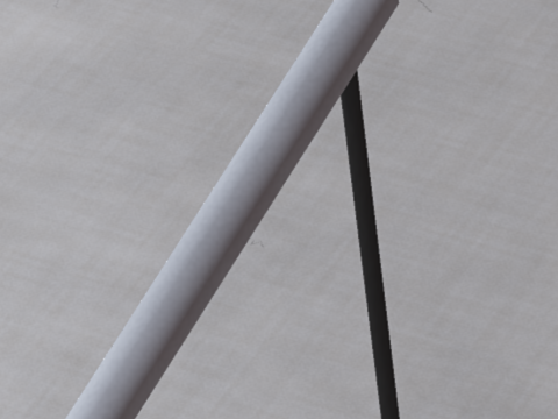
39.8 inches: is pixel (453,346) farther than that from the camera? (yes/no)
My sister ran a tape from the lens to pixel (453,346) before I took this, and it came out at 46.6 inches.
Yes.

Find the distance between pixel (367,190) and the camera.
25.4 inches.

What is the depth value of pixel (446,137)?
Depth: 49.8 inches.

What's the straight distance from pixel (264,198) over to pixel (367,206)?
I get 1.6 inches.

